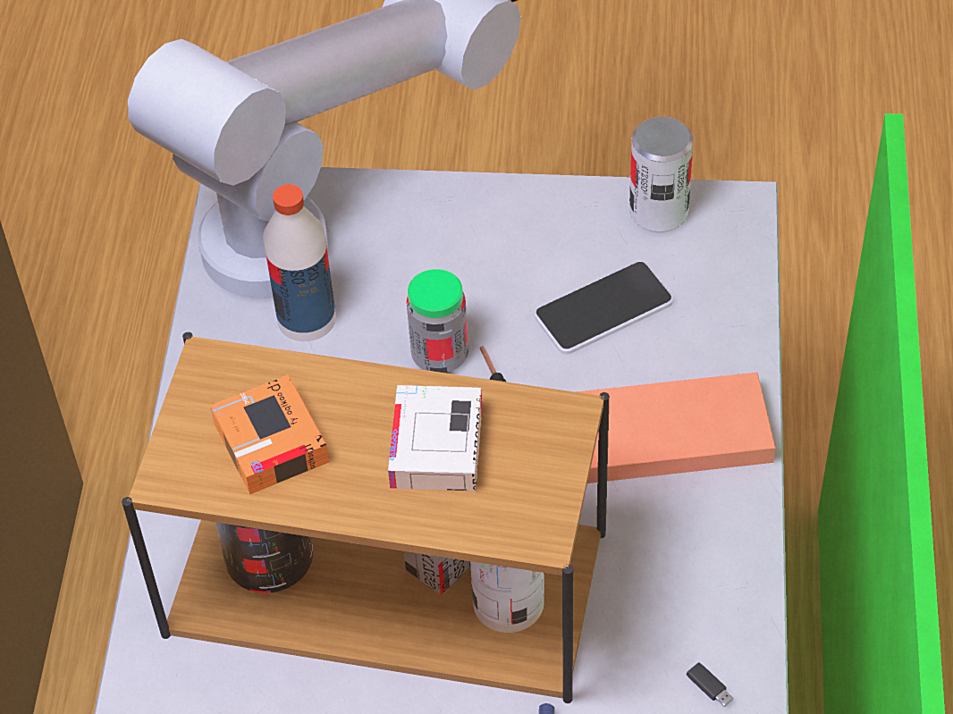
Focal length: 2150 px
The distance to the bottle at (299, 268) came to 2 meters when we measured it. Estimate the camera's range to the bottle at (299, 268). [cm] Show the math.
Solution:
Depth ≈ 200.0 cm (your figure)
No estimate is needed, so the answer is 200.0 cm.
